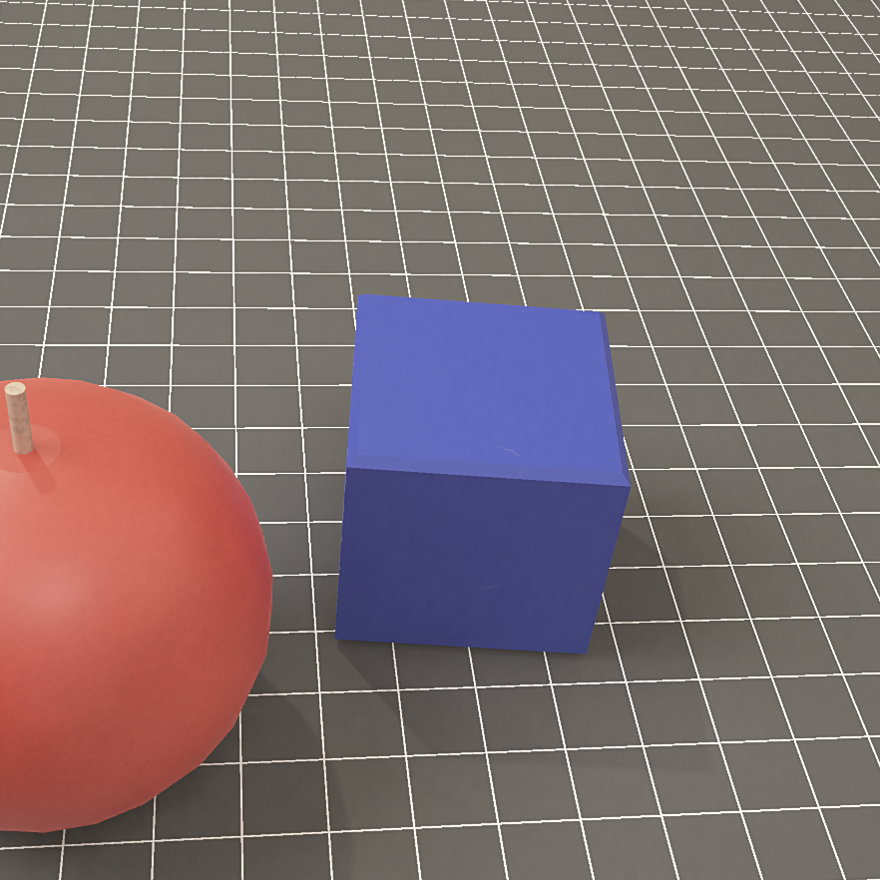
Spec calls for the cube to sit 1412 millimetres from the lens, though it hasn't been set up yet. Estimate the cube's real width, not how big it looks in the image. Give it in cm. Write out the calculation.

Depth ≈ 21.0 cm
Opposite edges: (347, 466), (629, 485)
Size in pixels = √((629 - 347)² + (485 - 466)²) = 283 px
Focal length ≈ 1380 px
Physical size = depth · size in pixels / focal length = 21.0 · 283 / 1380 = 4.3 cm
